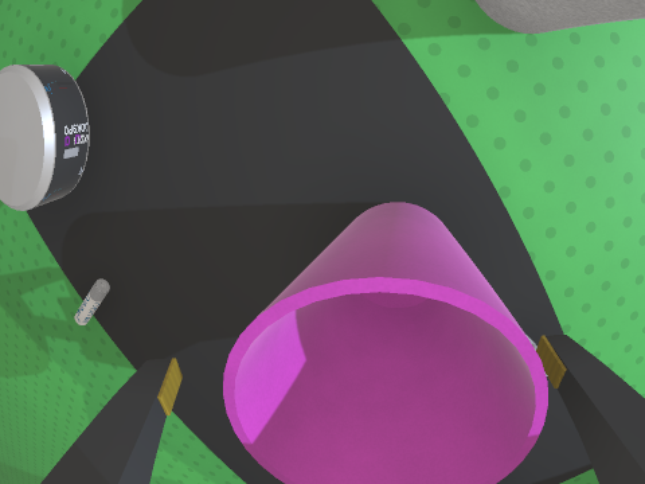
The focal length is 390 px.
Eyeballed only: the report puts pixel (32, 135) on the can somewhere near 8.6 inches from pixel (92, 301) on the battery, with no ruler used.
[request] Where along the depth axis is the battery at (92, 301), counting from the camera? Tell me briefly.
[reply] The camera is 8.6 inches from the battery at (92, 301).
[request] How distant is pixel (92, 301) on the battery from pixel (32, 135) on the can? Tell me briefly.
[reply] Straight line: 4.3 inches.
